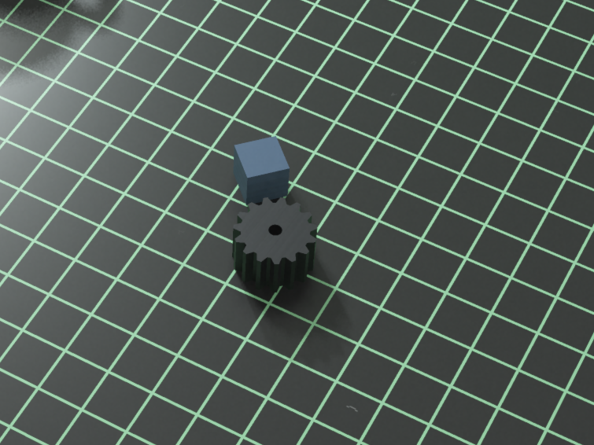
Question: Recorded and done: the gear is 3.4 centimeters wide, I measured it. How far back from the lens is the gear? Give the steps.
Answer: True size = 3.4 cm (your figure)
Endpoints: (233, 243), (315, 246)
Size in the image = √((315 - 233)² + (246 - 243)²) = 82 px
Focal length ≈ 1780 px
Depth = focal length × true size / size in the image = 1780 × 3.4 / 82 = 73.8 cm
